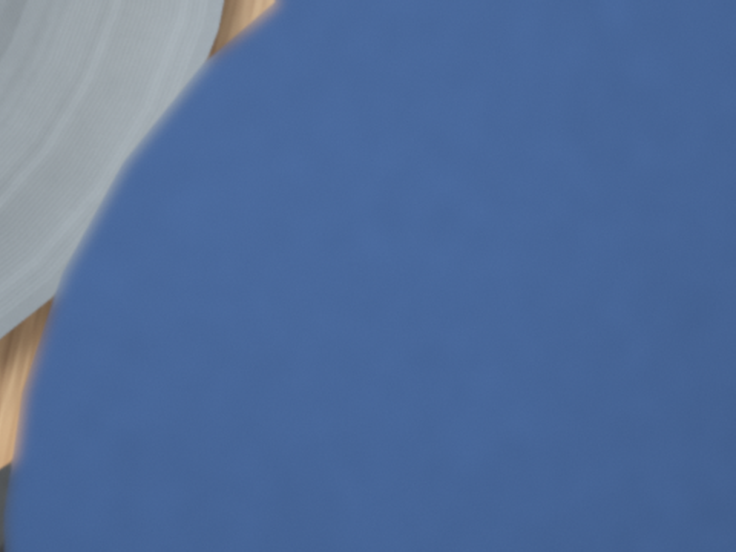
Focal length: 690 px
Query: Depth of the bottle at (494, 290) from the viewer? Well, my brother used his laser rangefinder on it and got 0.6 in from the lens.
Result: 0.6 in.
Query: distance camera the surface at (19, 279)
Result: Around 6.6 in.
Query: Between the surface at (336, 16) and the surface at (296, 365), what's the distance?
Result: Around 0.3 in.
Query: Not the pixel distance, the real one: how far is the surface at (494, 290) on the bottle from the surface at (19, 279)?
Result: Around 6.9 in.
